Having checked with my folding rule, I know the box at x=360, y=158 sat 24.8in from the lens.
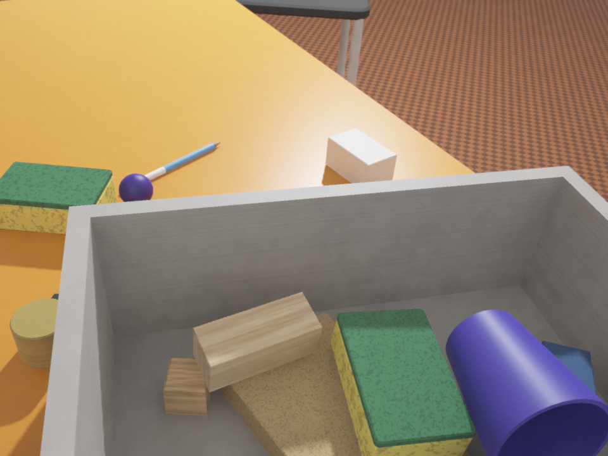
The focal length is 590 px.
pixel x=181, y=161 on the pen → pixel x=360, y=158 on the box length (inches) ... 7.8
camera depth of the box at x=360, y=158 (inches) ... 24.8
